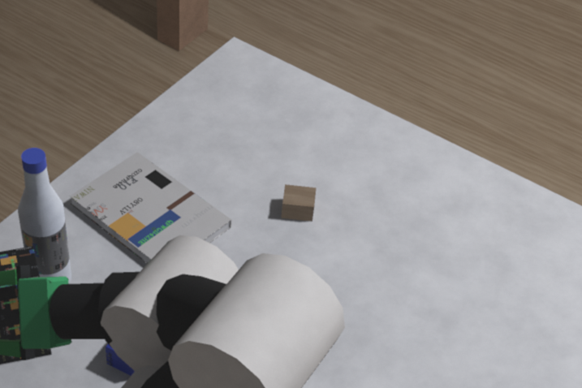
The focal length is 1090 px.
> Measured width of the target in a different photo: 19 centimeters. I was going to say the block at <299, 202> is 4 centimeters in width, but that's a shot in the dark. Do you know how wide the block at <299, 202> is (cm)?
5
